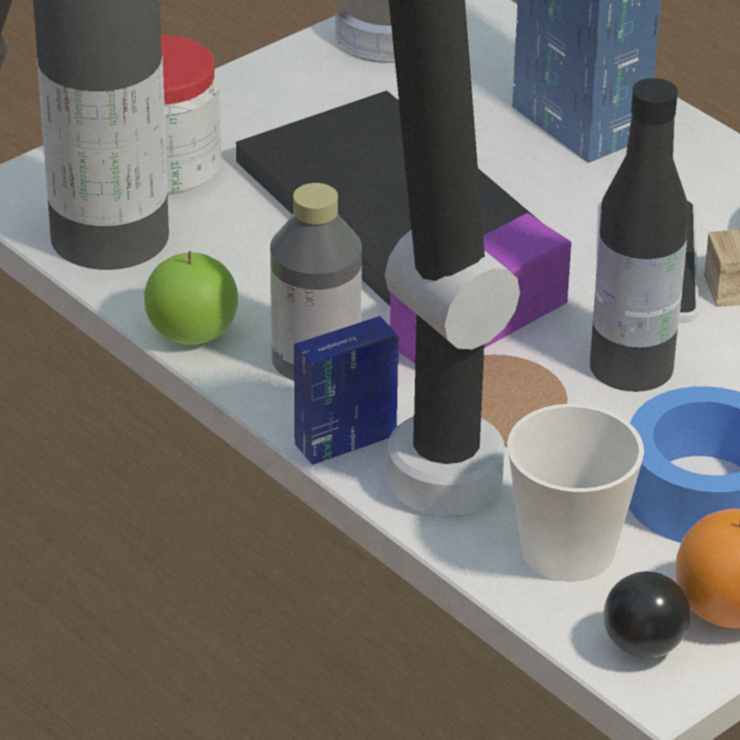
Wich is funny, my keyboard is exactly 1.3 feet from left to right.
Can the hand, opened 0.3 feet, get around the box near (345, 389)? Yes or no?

Yes.

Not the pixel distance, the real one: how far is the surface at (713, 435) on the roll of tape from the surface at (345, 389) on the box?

~0.8 feet.

